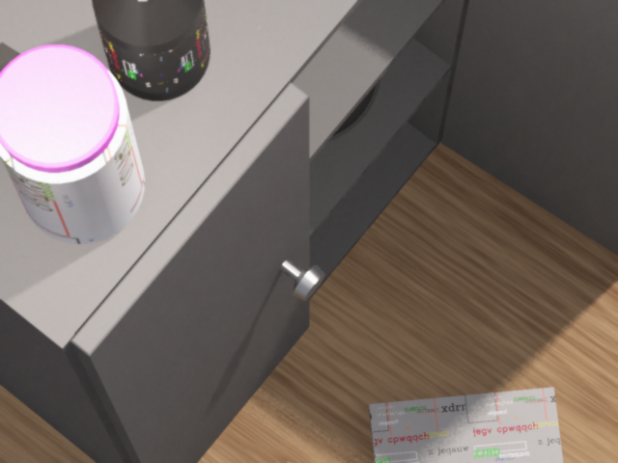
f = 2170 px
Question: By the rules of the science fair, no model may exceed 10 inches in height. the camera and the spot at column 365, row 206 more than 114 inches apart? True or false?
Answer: False

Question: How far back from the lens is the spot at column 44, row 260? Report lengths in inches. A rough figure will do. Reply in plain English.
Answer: In camera coordinates, the spot at column 44, row 260 has a depth of 49 inches.

